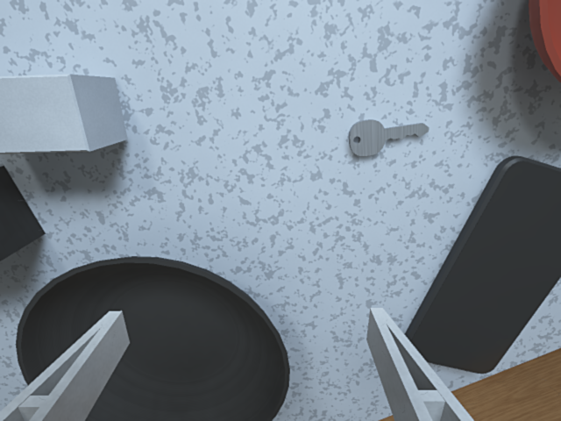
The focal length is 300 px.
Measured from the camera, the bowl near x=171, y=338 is 22 centimeters away.
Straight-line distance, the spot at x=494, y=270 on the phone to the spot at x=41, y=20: 29.1 centimeters.
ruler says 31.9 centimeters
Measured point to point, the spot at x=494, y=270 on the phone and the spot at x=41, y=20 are 31.9 centimeters apart.
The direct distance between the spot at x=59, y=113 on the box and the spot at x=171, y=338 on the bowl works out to 17.8 centimeters.
